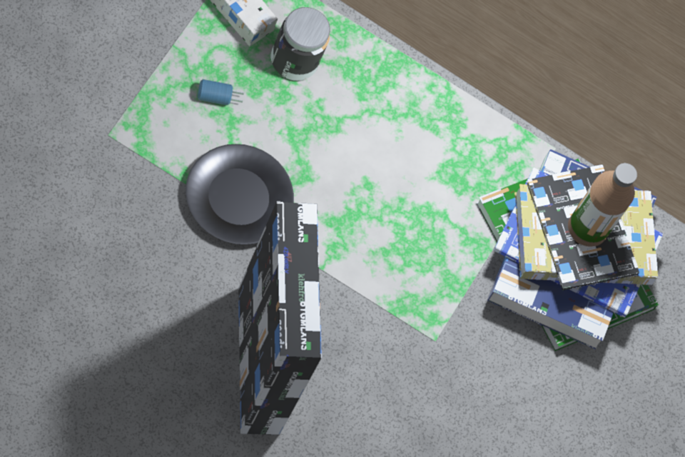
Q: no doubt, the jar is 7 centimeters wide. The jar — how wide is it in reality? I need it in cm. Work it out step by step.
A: True size = 7.0 cm (as stated)
So the width is 7.0 cm.
